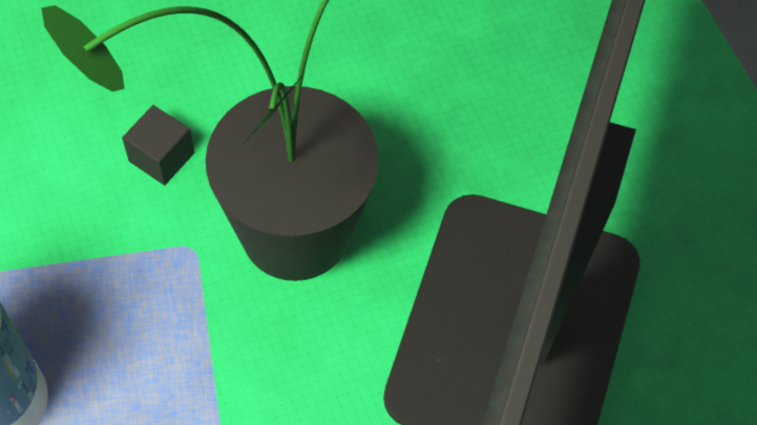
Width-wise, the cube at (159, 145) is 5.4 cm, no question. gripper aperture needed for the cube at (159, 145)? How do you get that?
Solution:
Real size: about 5.4 cm (your figure)
No estimate is needed, so the answer is 5.4 cm.
